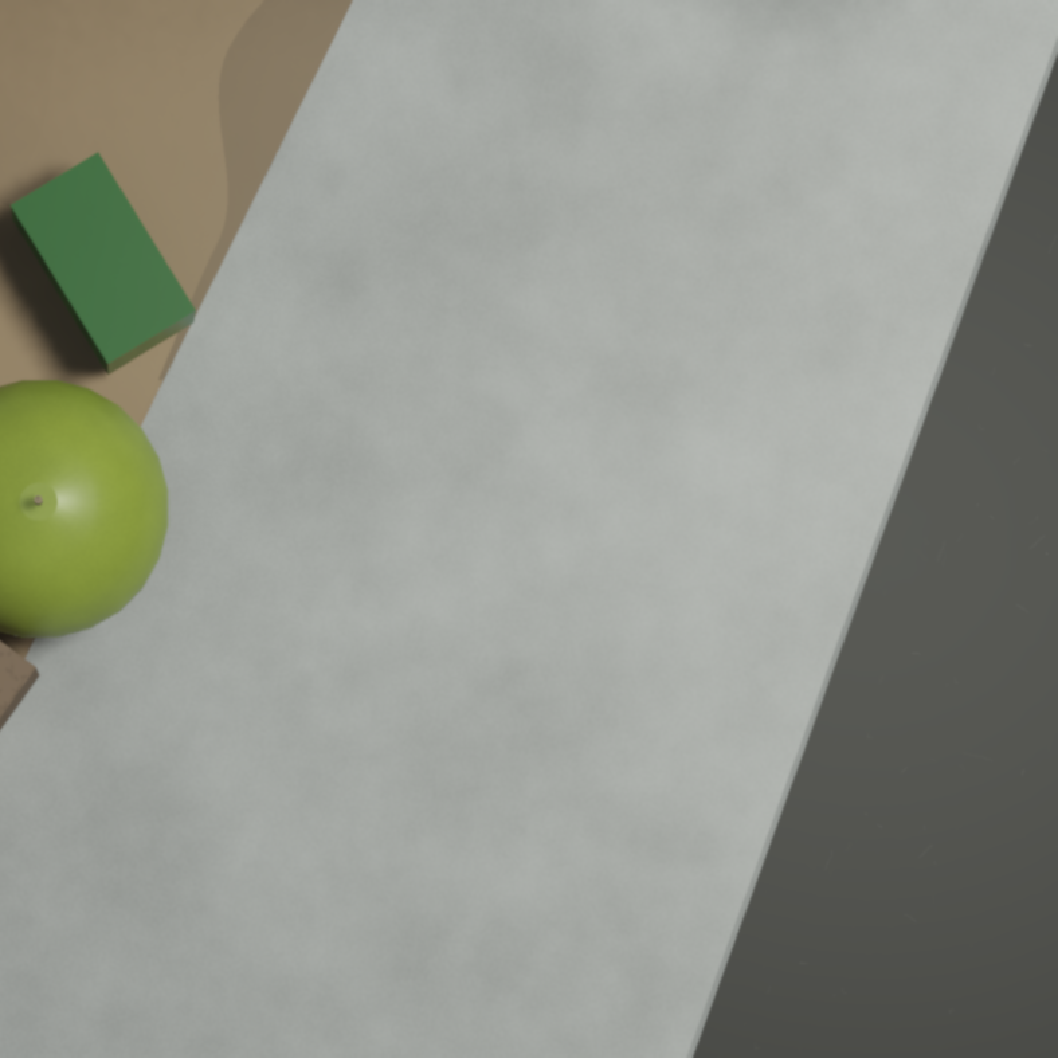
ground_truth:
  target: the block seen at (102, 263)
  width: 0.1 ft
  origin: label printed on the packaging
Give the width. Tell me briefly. 0.1 ft wide.
